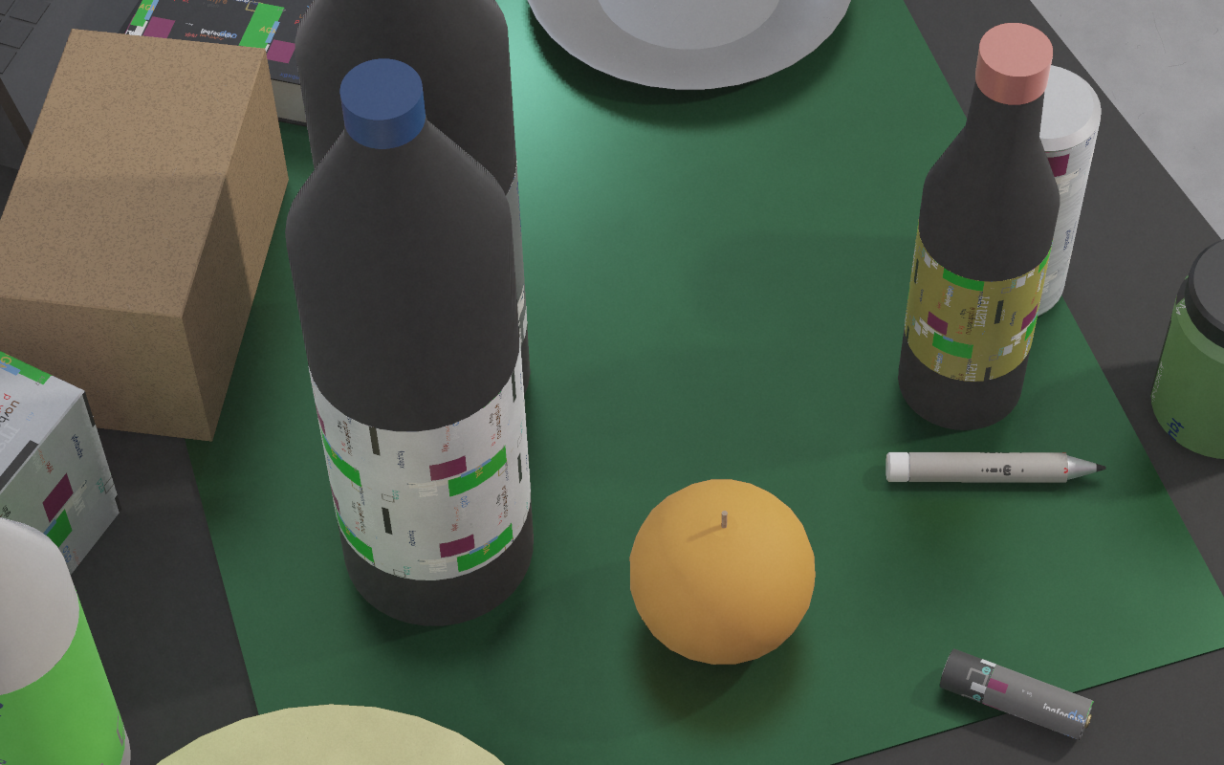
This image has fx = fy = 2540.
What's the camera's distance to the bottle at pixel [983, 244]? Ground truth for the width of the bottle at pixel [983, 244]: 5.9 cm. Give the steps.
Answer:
Physical span = 5.9 cm, as given
Opposite edges: (920, 212), (1052, 239)
Apparent span = sqrt((1052 - 920)^2 + (239 - 212)^2) = 135 px
Distance = focal length * physical span / apparent span = 2540 * 5.9 / 135 = 111.0 cm
